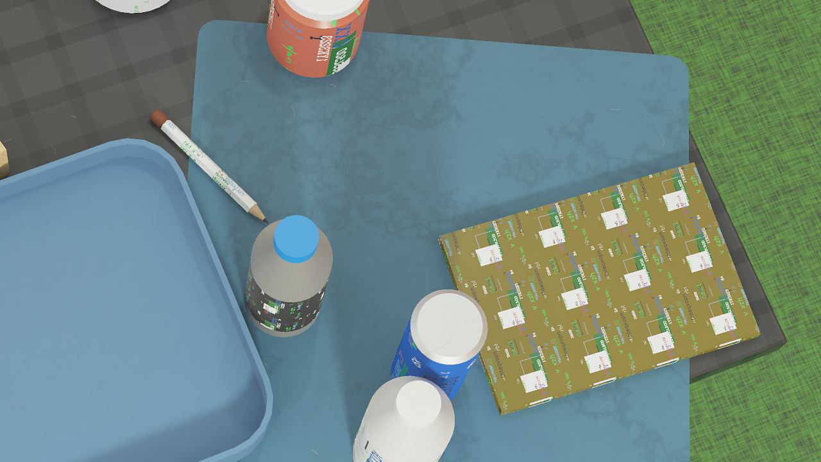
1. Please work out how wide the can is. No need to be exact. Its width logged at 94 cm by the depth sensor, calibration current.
Roughly 5 cm. The 94 cm figure must have the wrong number or unit.
